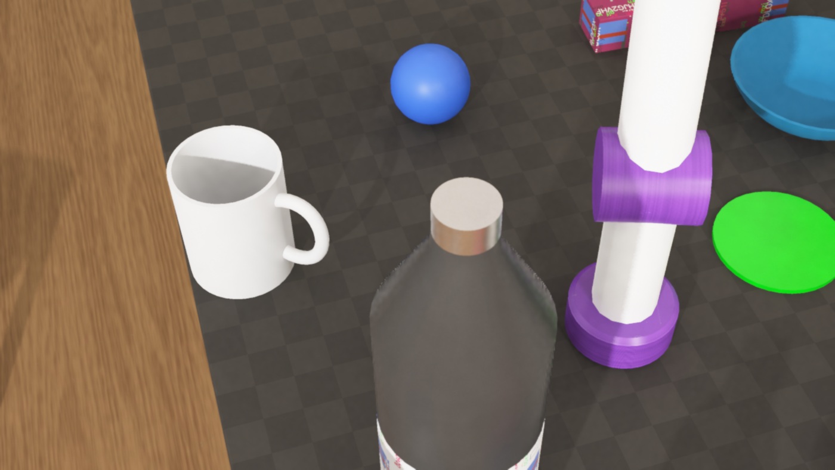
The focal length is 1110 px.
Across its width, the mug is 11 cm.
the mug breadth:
11 cm
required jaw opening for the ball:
8 cm
